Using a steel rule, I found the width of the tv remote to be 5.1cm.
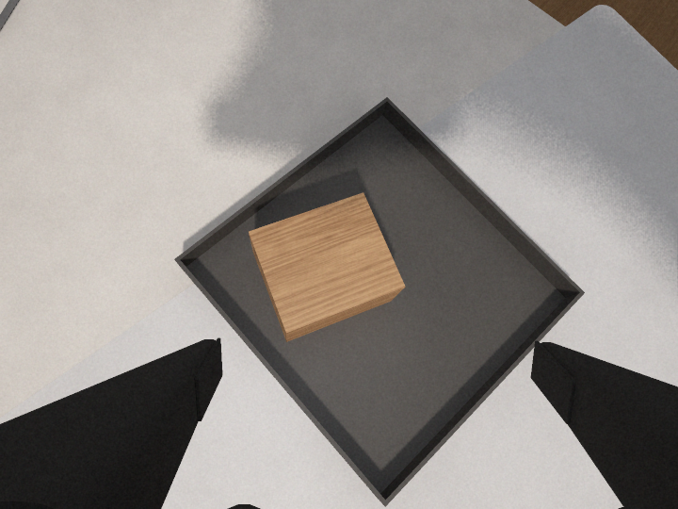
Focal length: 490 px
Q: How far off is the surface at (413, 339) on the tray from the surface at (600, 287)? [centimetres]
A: 11.9
